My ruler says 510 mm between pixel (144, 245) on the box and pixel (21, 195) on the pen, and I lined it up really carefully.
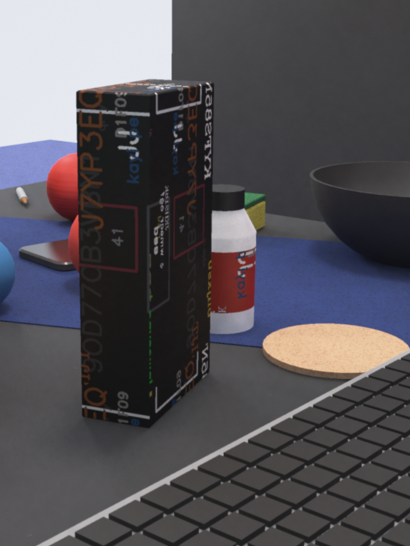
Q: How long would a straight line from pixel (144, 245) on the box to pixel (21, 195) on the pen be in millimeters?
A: 510 mm.
